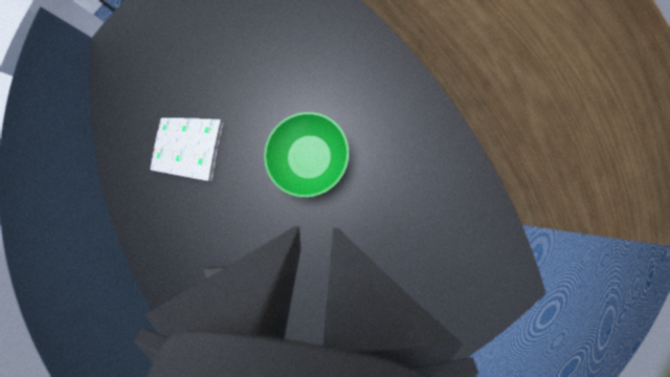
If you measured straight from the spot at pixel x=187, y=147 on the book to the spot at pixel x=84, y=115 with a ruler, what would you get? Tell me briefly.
Around 21 inches, point to point.
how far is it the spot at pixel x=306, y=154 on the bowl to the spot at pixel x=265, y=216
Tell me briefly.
~5 inches
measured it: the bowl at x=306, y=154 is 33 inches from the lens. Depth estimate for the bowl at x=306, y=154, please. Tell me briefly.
The camera is 33 inches from the bowl at x=306, y=154.
